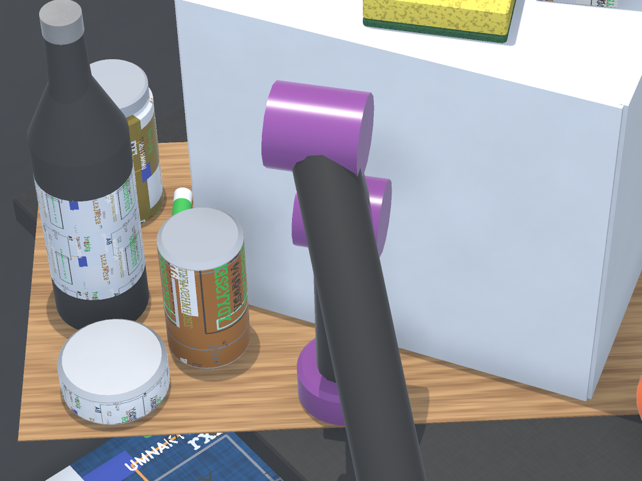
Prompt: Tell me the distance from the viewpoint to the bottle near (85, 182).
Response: 4.8 ft

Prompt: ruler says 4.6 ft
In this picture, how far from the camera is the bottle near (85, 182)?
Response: 4.6 ft

